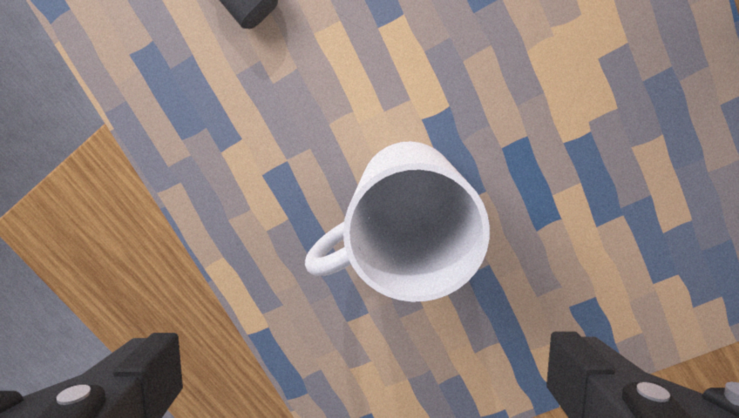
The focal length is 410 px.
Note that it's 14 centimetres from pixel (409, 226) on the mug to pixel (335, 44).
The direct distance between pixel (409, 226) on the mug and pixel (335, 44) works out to 14 centimetres.
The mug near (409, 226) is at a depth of 31.2 centimetres.
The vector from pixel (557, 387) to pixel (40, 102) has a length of 154.4 centimetres.
